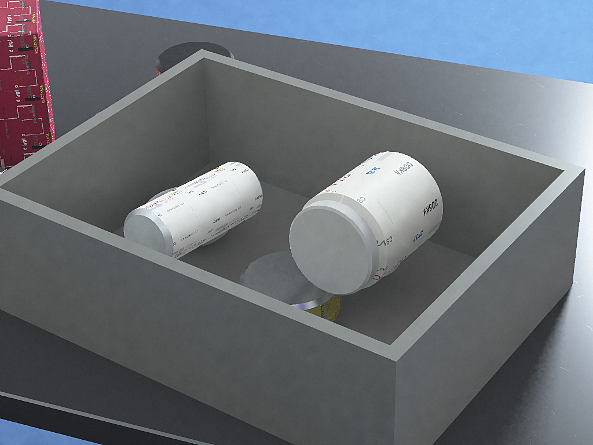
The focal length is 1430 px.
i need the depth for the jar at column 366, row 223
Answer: 1119 mm.
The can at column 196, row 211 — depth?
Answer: 1193 mm.
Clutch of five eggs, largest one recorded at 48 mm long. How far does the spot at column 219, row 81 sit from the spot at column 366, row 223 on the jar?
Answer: 300 mm.
